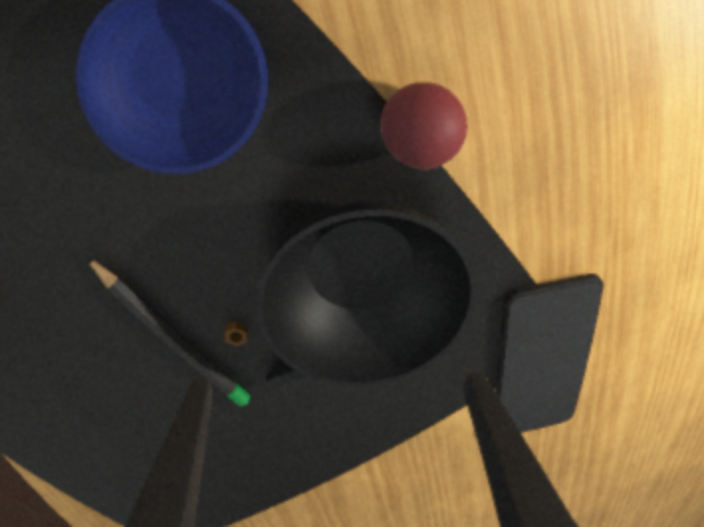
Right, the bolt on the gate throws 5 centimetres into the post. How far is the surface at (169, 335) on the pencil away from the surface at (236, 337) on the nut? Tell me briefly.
approx 4.1 centimetres

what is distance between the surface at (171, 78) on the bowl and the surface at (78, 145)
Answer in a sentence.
It's about 6.5 centimetres.

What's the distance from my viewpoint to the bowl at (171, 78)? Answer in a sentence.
I'd say 22.4 centimetres.

